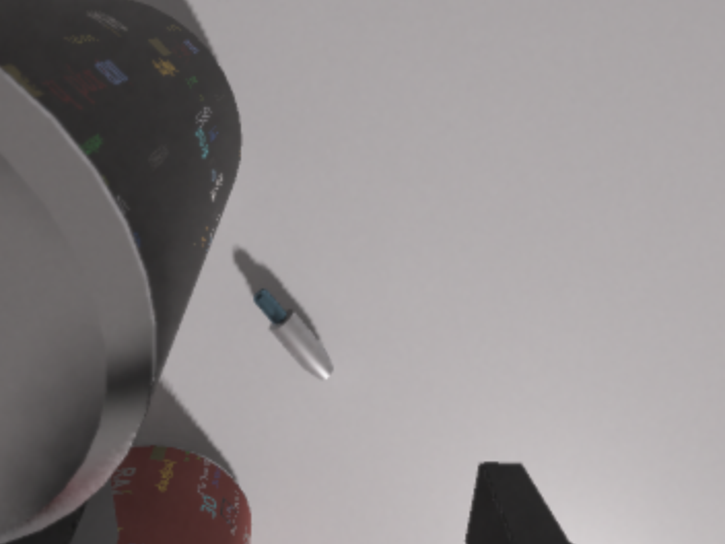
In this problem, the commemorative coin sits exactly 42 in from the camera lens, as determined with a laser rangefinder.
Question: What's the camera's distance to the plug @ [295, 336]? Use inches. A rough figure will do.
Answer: Around 7 in.

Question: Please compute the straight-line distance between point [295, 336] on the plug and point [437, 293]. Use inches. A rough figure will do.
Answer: Around 2 in.

